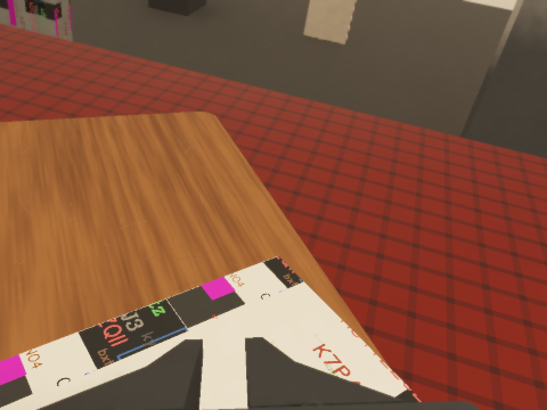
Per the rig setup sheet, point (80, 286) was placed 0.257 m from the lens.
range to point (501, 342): 0.275 m.
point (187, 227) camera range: 0.309 m.
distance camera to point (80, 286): 0.257 m.
